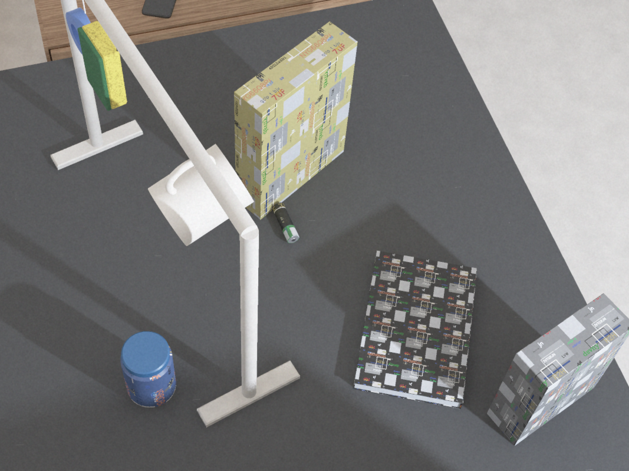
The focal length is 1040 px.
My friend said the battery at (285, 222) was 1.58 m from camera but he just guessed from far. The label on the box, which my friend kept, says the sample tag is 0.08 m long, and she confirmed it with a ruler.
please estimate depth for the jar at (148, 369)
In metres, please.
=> It's roughly 1.44 m from the lens.
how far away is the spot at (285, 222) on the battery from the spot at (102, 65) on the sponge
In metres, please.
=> Straight line: 0.46 m.
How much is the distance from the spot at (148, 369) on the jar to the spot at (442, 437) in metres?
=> I'd say 0.45 m.
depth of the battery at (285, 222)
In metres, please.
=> About 1.7 m from the camera.
